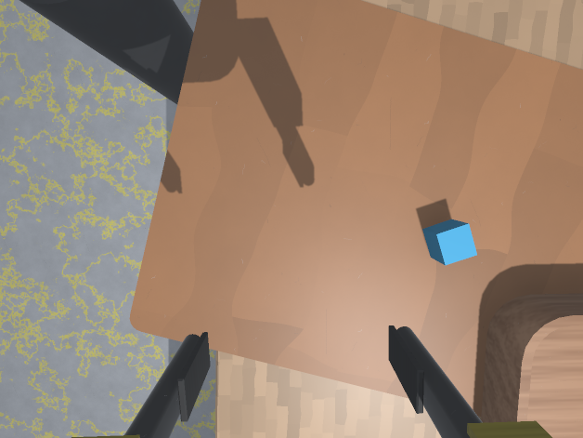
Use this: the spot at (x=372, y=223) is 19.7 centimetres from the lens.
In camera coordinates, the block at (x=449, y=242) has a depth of 18 centimetres.
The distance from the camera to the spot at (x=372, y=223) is 19.7 centimetres.
